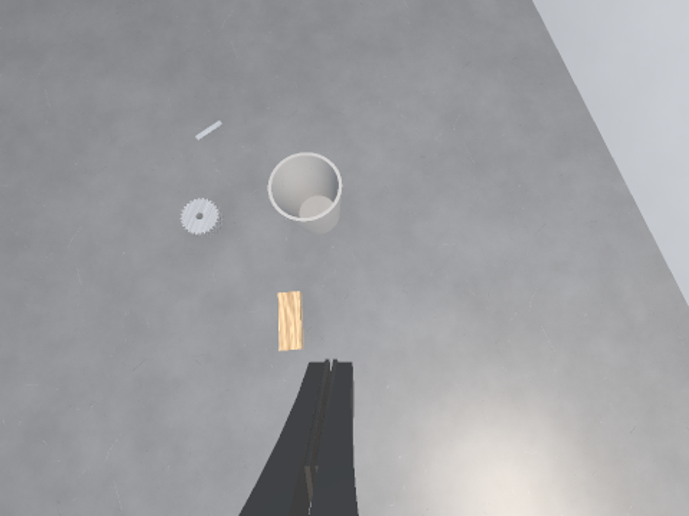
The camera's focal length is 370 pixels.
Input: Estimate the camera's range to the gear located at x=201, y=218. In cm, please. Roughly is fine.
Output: It's roughly 42 centimeters from the lens.
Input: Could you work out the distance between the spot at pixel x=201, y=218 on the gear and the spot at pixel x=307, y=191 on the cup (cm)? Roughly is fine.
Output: Estimated: 12 centimeters.
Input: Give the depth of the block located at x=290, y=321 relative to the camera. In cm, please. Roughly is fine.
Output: Somewhere near 38 centimeters.
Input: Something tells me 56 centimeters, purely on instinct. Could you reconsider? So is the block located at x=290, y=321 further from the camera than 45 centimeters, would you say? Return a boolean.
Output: False
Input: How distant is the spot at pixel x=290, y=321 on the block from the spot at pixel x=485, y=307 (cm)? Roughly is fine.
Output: ~20 centimeters
